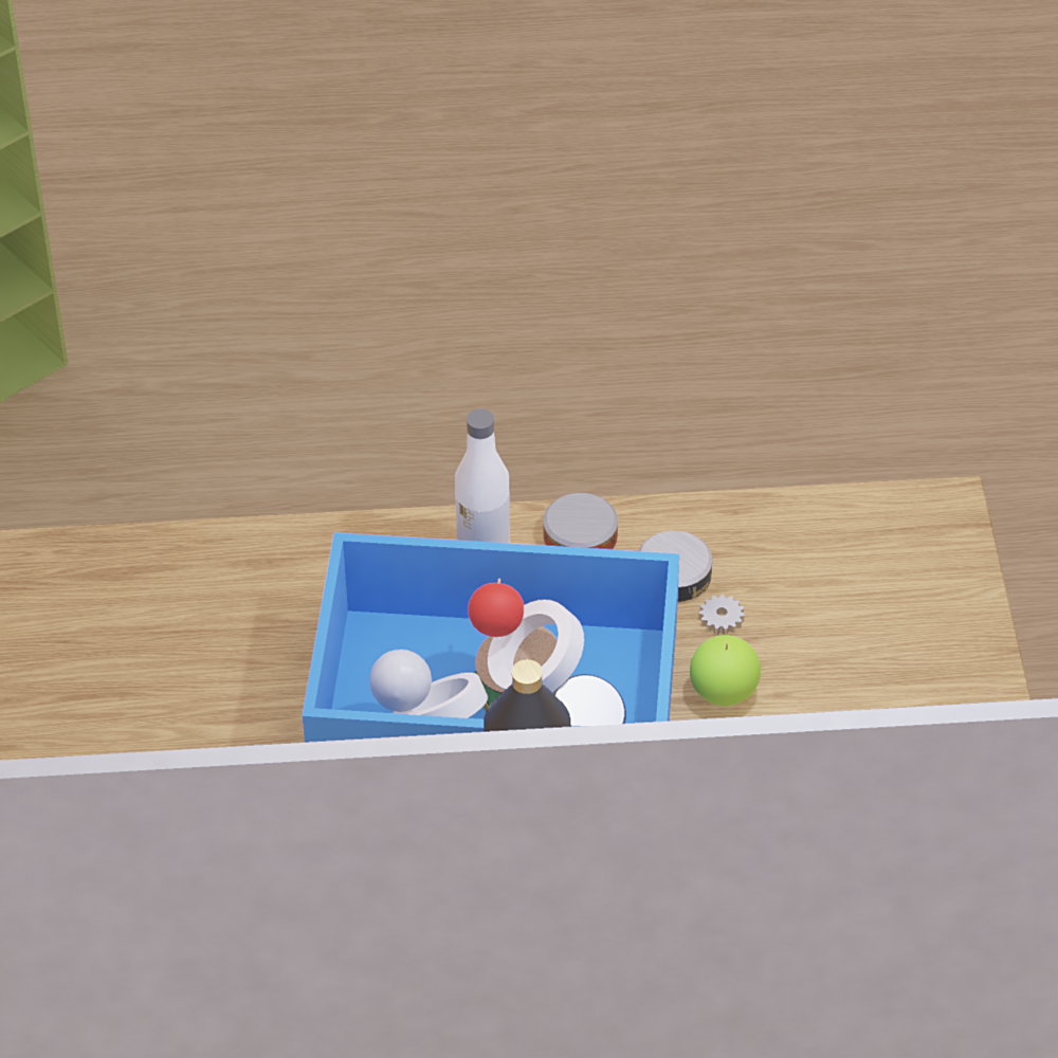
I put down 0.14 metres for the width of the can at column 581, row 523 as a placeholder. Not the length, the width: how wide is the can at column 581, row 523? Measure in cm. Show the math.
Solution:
Depth ~ 371.0 cm
Edges: (544, 518), (617, 522)
Apparent size = sqrt((617 - 544)**2 + (522 - 518)**2) = 73 px
Focal length ~ 3260 px
True size = depth * apparent size / focal length = 371.0 * 73 / 3260 = 8.3 cm
